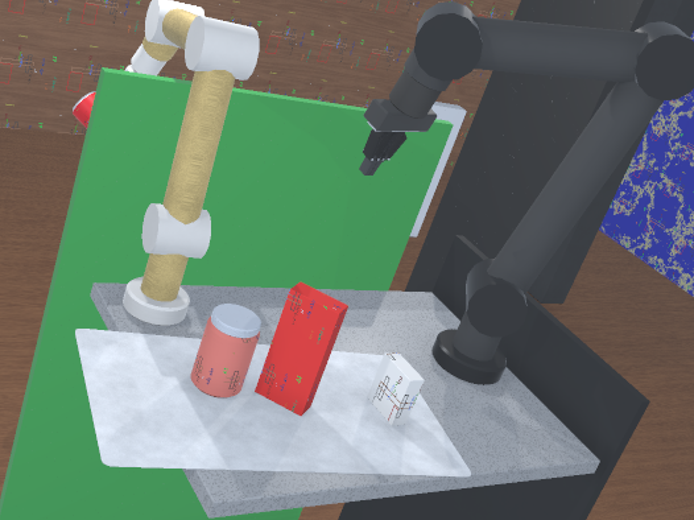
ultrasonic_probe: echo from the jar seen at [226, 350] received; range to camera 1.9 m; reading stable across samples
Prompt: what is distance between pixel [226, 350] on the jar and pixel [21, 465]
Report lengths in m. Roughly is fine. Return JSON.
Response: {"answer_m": 1}

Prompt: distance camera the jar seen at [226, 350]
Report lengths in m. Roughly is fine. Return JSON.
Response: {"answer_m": 1.9}

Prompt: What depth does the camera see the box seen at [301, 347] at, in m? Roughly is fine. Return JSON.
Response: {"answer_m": 1.9}

